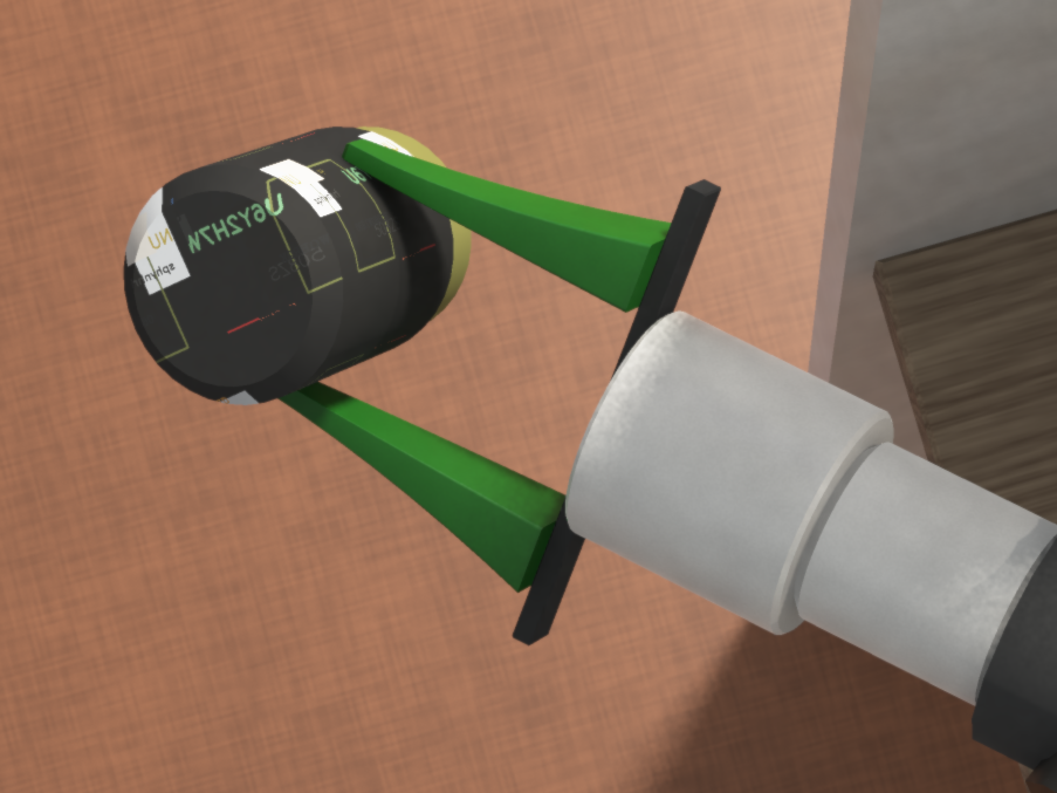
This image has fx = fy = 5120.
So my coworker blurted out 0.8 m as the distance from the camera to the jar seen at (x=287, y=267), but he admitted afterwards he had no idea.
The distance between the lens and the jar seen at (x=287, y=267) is 1.33 m.
